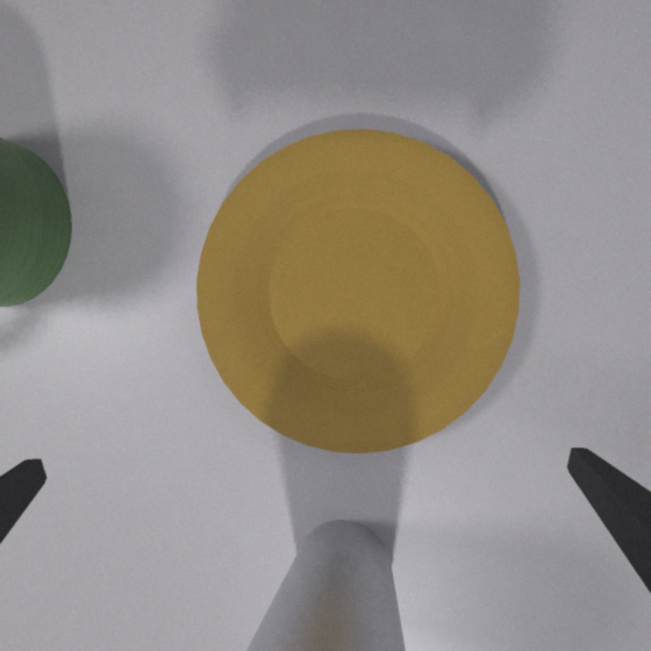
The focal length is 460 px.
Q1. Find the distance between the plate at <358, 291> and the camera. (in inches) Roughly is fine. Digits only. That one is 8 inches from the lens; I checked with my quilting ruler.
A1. 8

